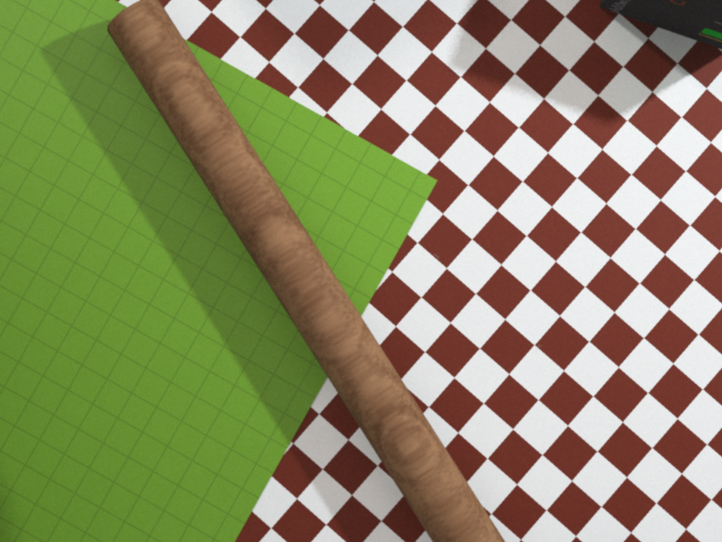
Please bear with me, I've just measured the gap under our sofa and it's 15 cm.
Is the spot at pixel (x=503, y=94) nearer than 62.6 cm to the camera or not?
yes
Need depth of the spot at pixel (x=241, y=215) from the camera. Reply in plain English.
Along the camera's viewing axis, the spot at pixel (x=241, y=215) is 50.2 cm out.
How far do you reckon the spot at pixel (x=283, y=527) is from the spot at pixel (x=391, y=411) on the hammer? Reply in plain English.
From the spot at pixel (x=391, y=411) on the hammer to the spot at pixel (x=283, y=527) it is 7.1 cm.
